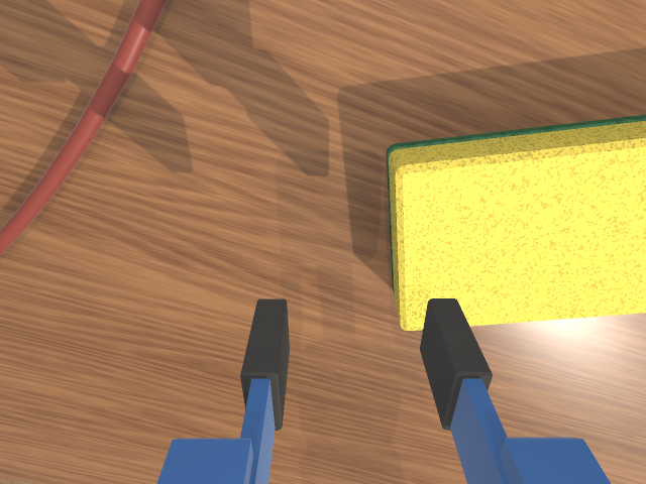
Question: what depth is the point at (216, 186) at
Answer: 14.9 centimetres, roughly.

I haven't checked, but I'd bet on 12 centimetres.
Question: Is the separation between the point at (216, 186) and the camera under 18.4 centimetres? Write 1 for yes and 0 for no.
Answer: 1

